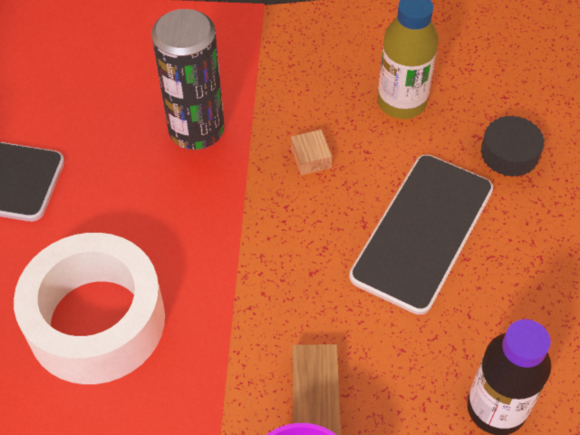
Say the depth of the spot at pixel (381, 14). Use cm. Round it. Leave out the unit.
98

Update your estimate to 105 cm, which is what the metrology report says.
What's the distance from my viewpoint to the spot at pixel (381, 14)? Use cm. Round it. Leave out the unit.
105

